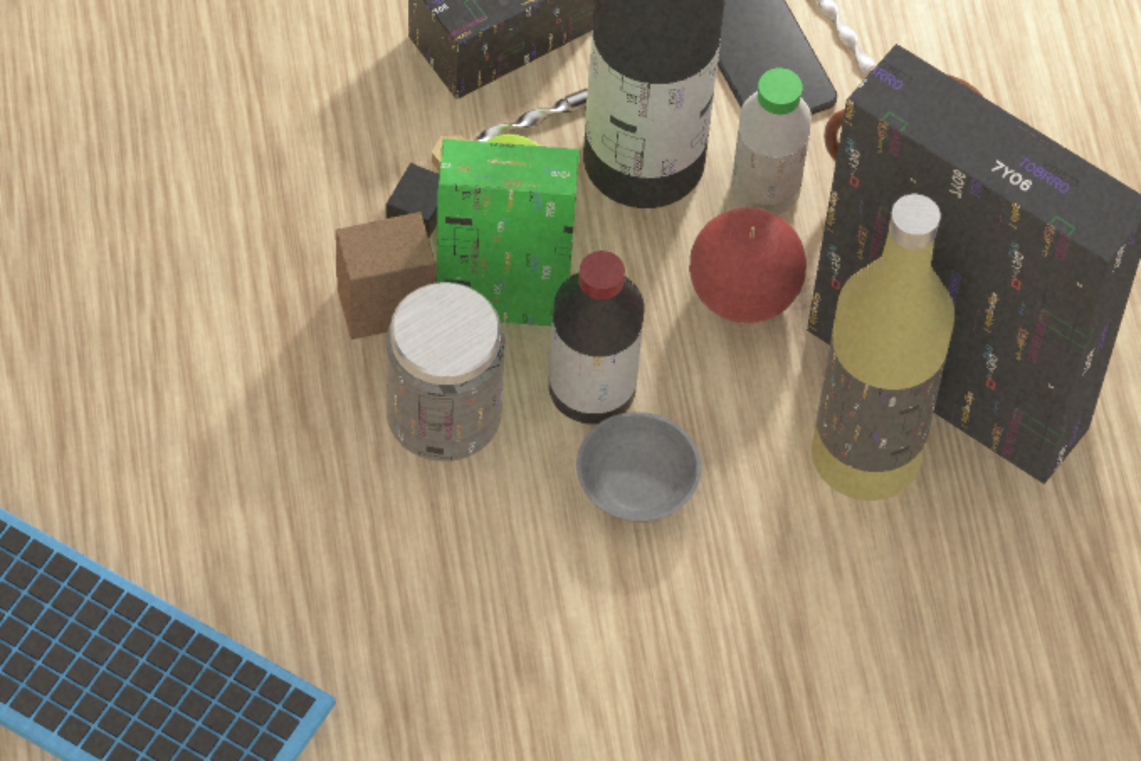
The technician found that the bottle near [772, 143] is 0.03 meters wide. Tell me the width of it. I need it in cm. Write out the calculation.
Real size ~ 3.0 cm (from the question)
Answer: 3.0 cm
